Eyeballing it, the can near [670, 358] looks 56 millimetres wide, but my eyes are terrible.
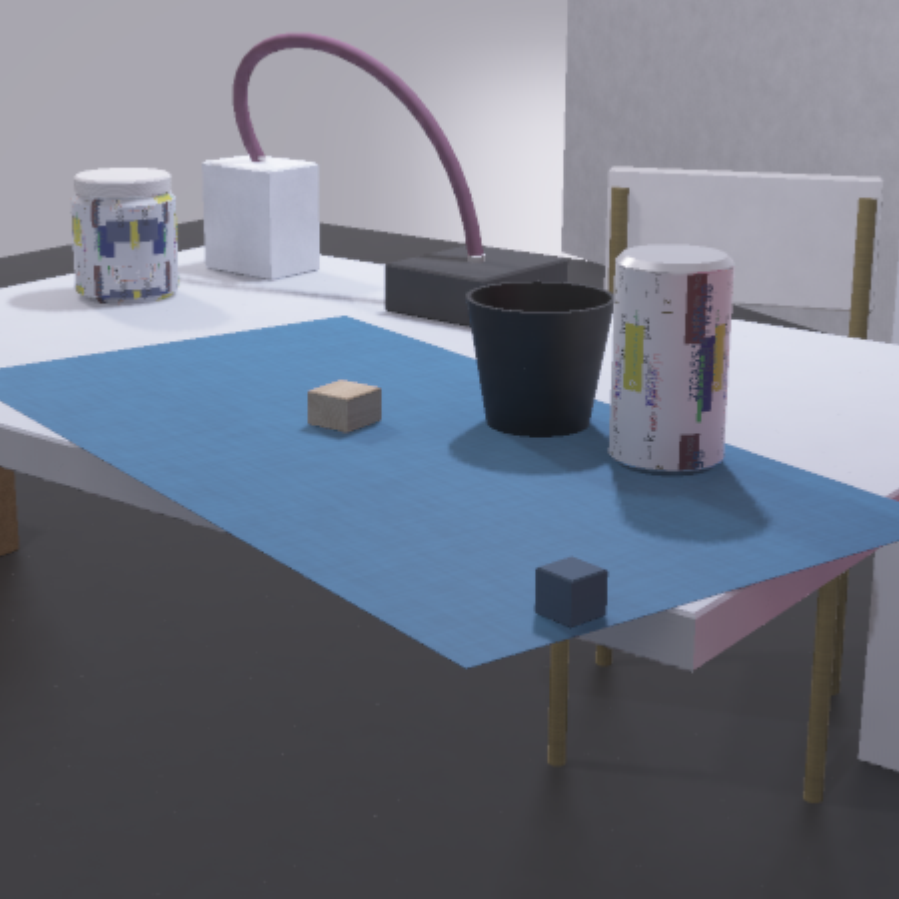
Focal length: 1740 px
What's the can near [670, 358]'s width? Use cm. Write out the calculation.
Distance from the camera ≈ 97.8 cm
Edges: (612, 356), (728, 362)
Span in the image = sqrt((728 - 612)^2 + (362 - 356)^2) = 116 px
Actual span = distance from the camera * span in the image / focal length = 97.8 * 116 / 1740 = 6.5 cm
